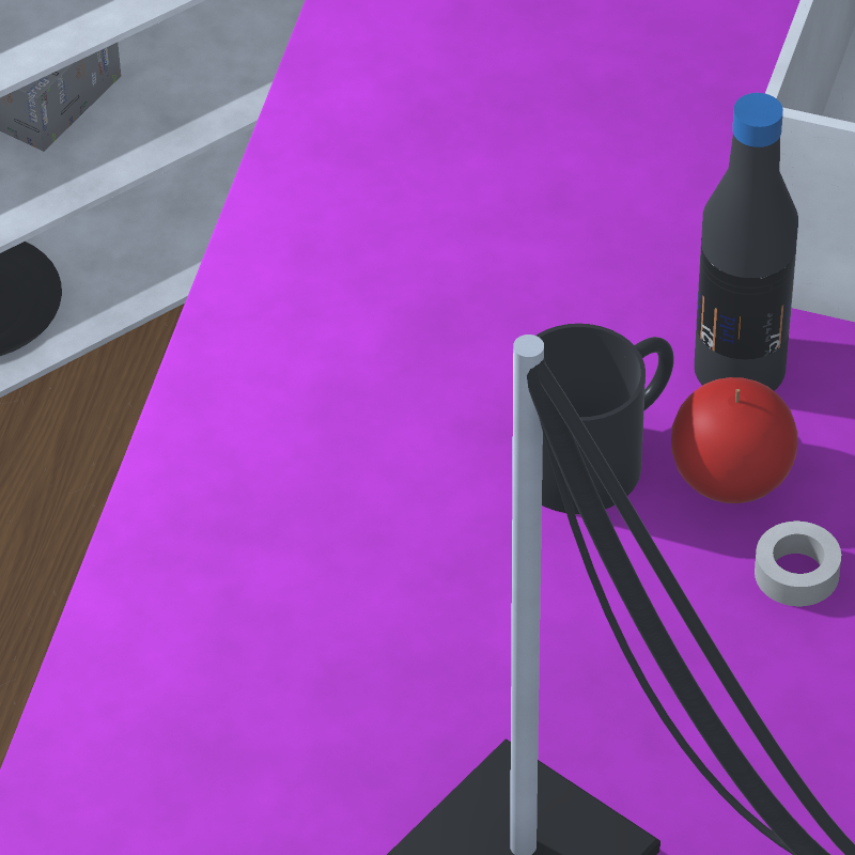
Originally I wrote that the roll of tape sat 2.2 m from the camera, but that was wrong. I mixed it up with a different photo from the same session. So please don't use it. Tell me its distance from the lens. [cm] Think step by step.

Actual size ~ 5.2 cm
Edge pixels: (756, 563), (840, 563)
Apparent size = 840 - 756 = 84 px
Focal length ~ 3820 px
Distance from the camera = focal length * actual size / apparent size = 3820 * 5.2 / 84 = 236.5 cm
